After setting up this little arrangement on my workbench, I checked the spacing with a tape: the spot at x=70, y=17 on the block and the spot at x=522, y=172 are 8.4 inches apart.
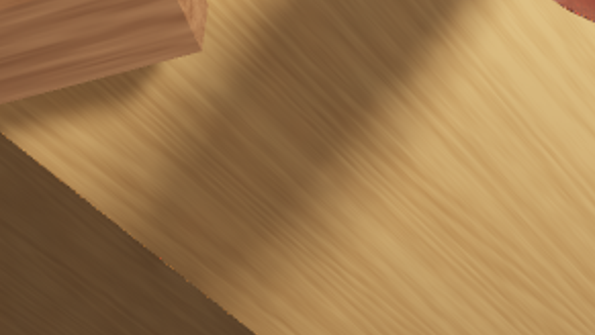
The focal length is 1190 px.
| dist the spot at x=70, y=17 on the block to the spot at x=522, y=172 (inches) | 8.4 |
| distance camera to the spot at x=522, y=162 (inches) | 20.8 |
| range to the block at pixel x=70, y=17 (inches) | 17.4 |
